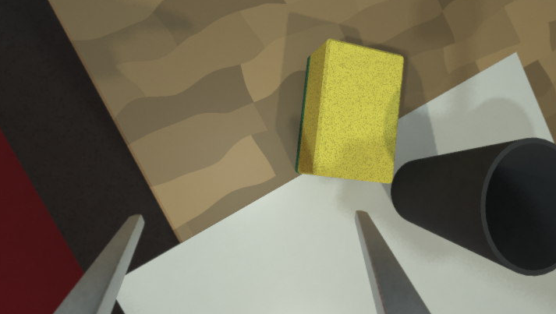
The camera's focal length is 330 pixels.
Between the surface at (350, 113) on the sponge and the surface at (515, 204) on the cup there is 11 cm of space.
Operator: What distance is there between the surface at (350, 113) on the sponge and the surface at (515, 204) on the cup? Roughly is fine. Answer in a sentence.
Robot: Going straight from the surface at (350, 113) on the sponge to the surface at (515, 204) on the cup covers 11 cm.
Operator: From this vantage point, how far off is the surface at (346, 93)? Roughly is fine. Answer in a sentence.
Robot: The surface at (346, 93) is at a depth of 18 cm.
